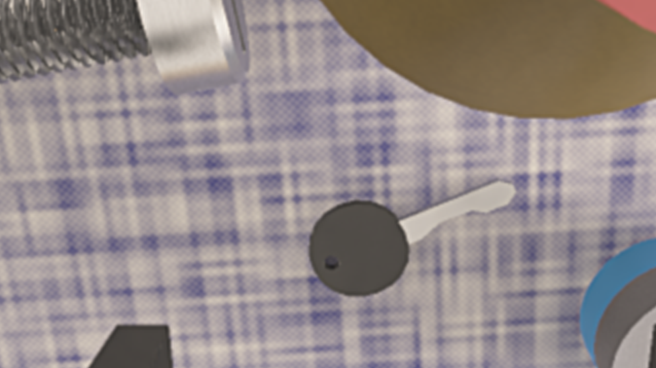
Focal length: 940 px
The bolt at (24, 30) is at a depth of 197 mm.
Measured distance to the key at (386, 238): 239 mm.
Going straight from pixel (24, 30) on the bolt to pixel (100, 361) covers 76 mm.
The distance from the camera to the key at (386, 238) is 239 mm.
